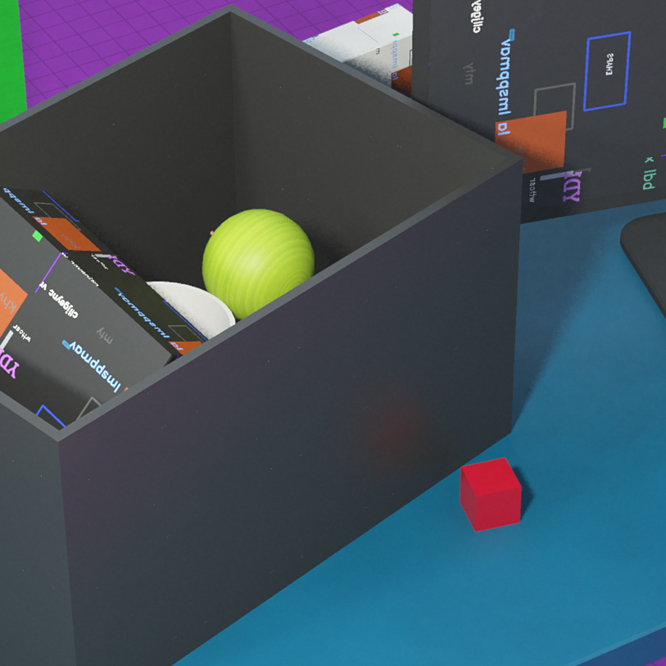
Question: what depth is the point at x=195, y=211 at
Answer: About 2.01 m.

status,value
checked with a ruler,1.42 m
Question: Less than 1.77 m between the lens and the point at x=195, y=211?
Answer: Yes.

